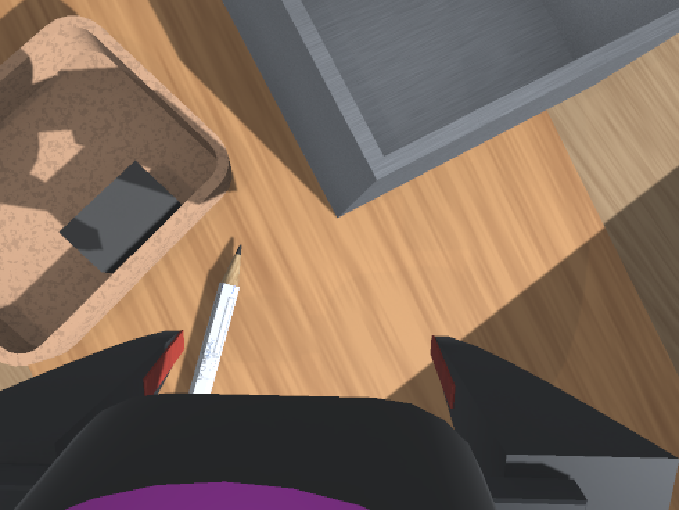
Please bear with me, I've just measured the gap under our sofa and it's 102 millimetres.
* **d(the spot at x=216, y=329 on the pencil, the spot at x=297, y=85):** 105 millimetres
